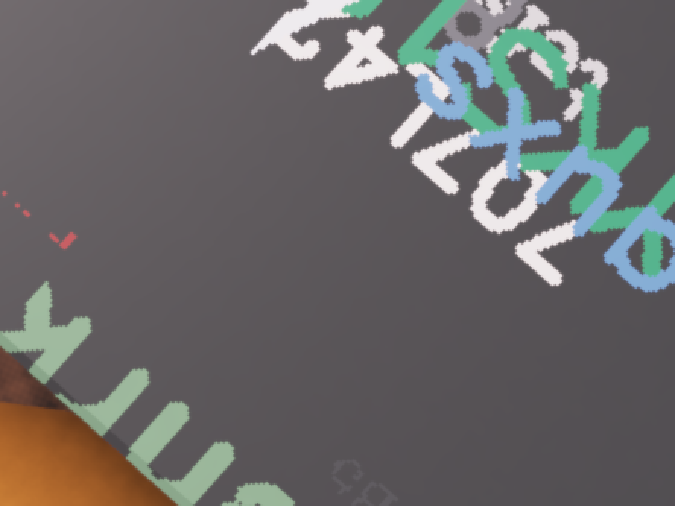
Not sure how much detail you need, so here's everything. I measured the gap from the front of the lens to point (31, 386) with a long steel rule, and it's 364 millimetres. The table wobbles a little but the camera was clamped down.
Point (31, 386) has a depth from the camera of 364 millimetres.
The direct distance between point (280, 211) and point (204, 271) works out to 7 millimetres.
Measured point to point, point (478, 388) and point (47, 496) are 156 millimetres apart.
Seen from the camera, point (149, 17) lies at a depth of 154 millimetres.
